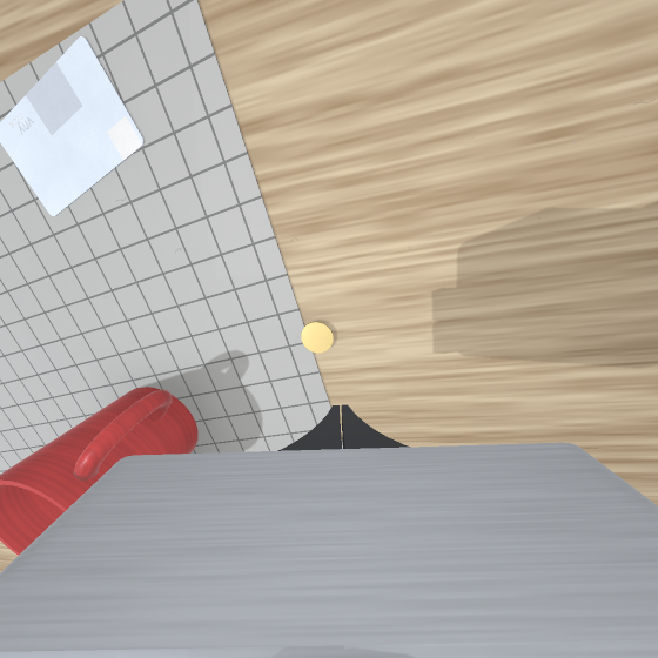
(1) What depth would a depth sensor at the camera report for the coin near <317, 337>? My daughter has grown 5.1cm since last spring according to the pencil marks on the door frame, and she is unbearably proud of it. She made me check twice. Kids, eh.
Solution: 17.3cm
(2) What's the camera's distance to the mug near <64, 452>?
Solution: 15cm
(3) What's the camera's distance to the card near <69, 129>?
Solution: 15.8cm
